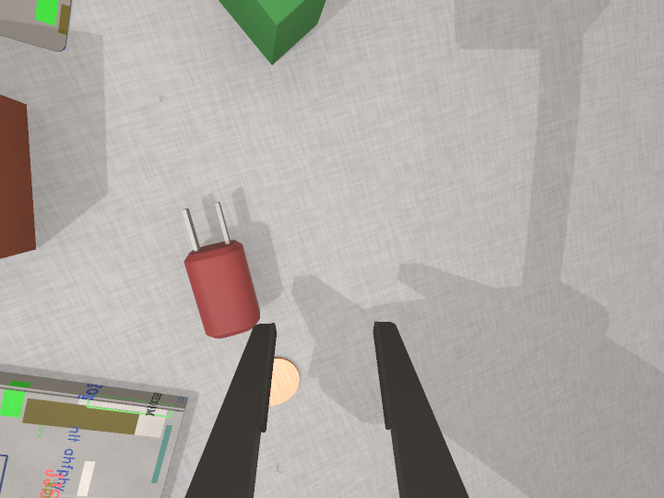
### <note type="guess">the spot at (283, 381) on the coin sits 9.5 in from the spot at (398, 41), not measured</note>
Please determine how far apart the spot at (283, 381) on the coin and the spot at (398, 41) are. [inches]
6.8 in

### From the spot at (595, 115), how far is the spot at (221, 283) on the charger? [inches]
8.4 in

